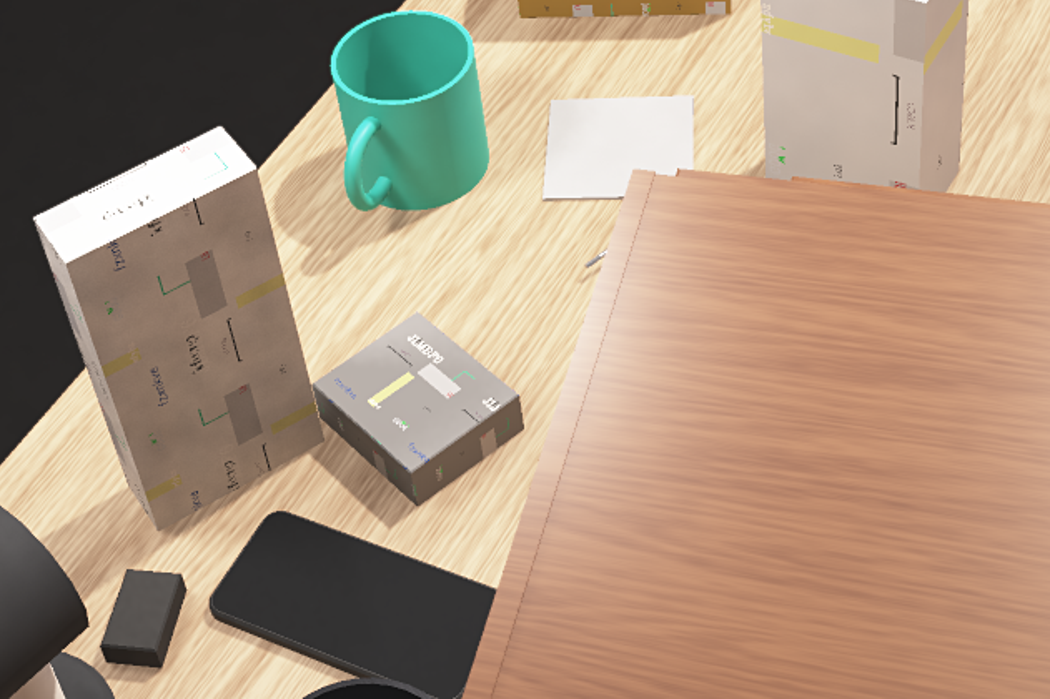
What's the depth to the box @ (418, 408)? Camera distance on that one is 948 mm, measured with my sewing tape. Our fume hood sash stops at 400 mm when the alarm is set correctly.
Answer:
948 mm
